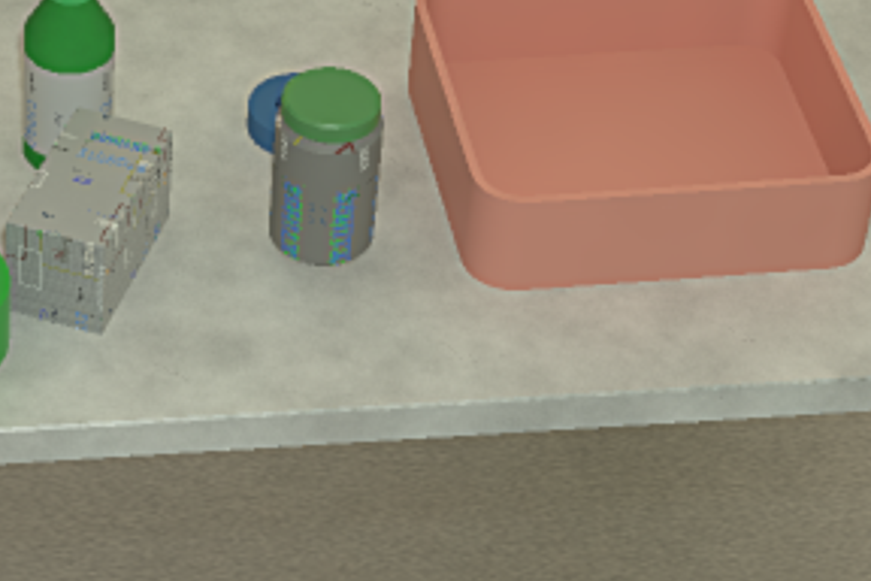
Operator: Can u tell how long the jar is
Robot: 0.13 metres.
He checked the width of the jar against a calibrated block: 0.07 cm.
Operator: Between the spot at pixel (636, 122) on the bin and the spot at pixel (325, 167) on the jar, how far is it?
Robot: 0.28 metres.
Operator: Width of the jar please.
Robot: 0.07 cm can't be right. It looks like about 0.07 metres.
